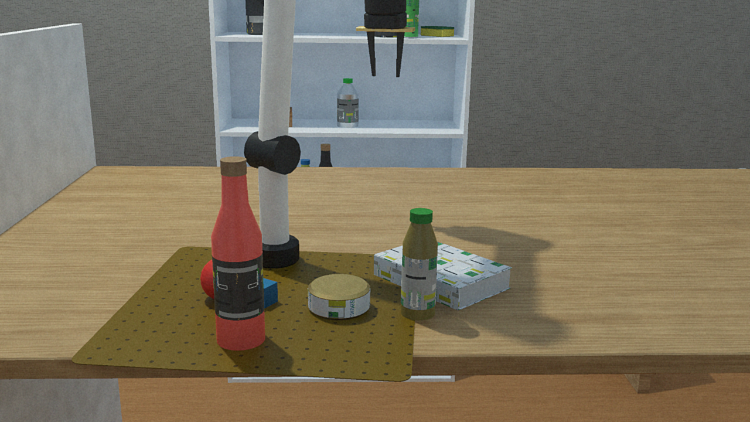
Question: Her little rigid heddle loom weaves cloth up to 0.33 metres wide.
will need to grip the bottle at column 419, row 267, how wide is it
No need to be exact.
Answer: 0.05 metres

